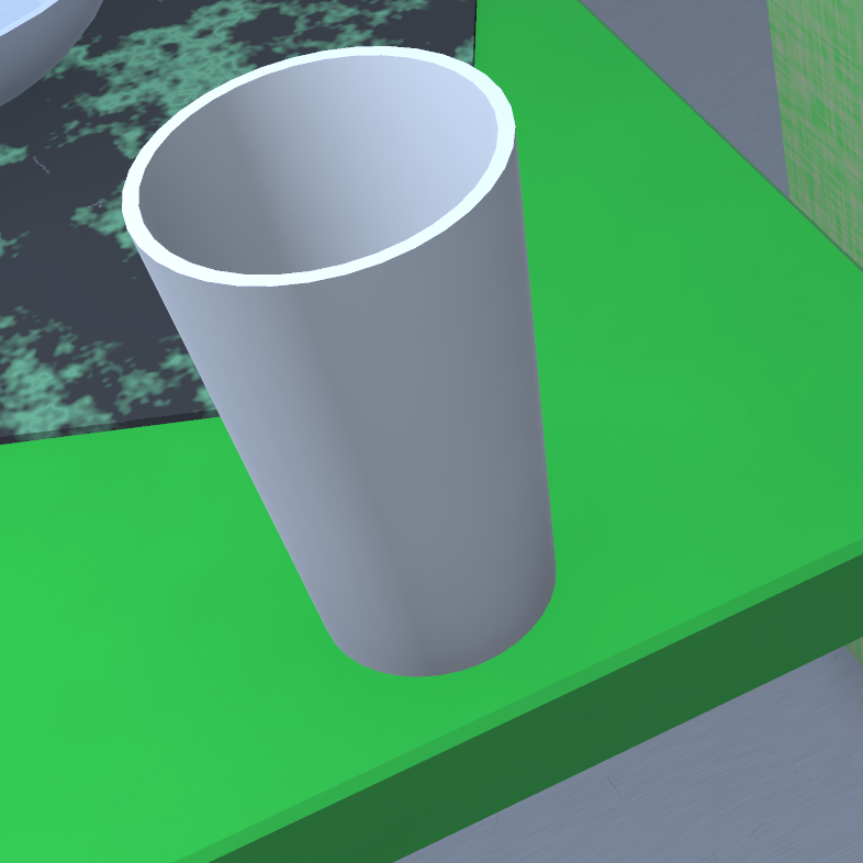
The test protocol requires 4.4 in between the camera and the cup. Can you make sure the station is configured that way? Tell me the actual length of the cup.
Roughly 4.8 in.
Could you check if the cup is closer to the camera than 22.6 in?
Yes.
